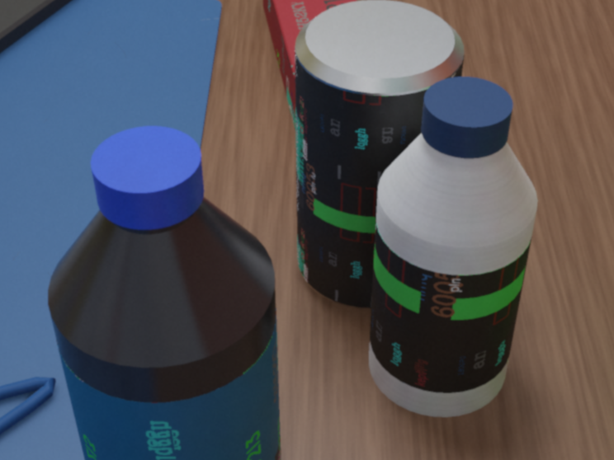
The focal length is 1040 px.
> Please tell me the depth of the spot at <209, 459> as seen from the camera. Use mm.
roughly 326 mm
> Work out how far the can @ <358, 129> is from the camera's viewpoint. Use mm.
roughly 393 mm
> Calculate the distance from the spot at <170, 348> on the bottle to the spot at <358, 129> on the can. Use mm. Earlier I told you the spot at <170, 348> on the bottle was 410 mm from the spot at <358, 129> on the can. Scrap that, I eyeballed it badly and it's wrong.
roughly 136 mm
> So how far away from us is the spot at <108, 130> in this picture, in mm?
roughly 559 mm
